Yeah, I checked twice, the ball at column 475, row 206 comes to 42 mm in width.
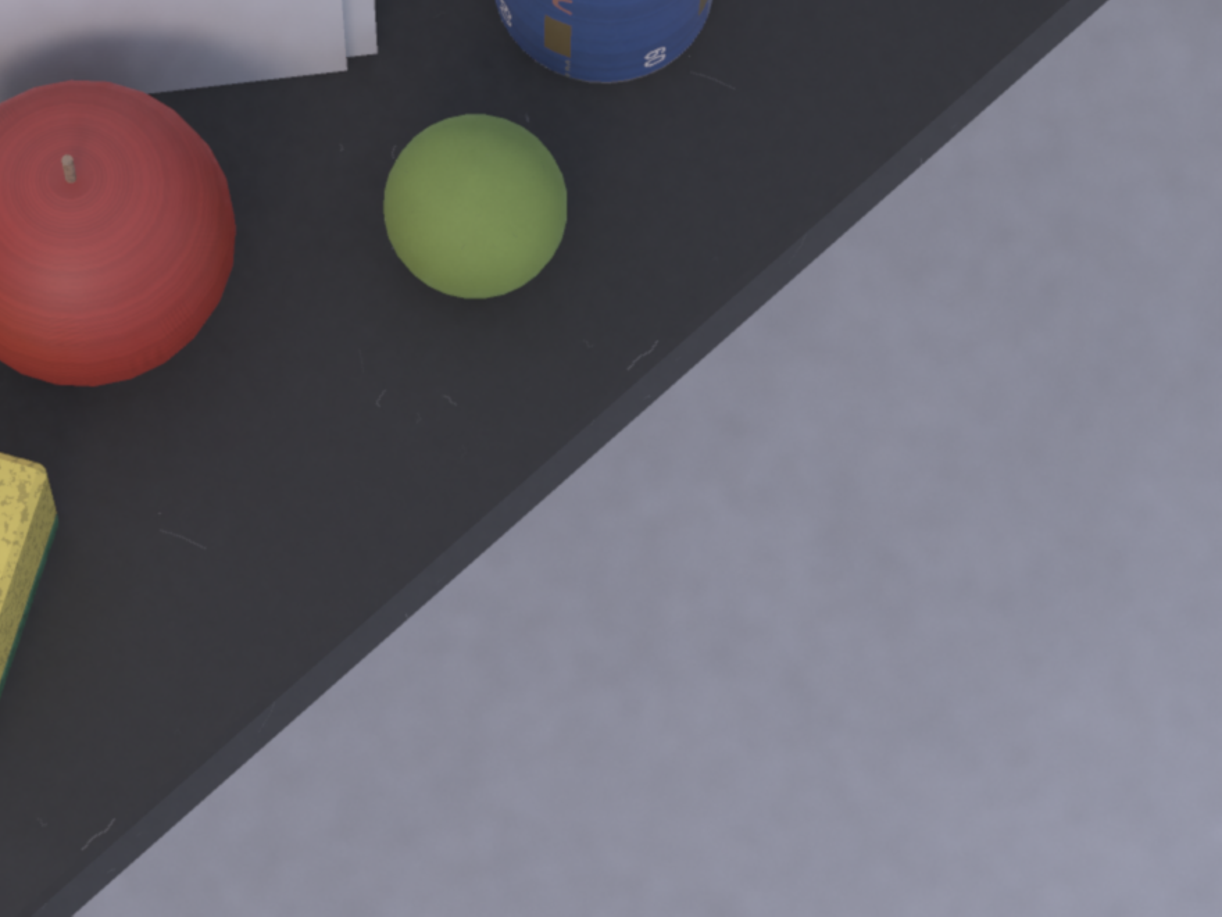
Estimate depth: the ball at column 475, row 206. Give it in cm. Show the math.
True size = 4.2 cm (from the question)
Edges: (385, 207), (565, 207)
Size in pixels = 565 - 385 = 180 px
Focal length: about 4900 px
Distance from the camera = focal length * true size / size in pixels = 4900 * 4.2 / 180 = 114.3 cm
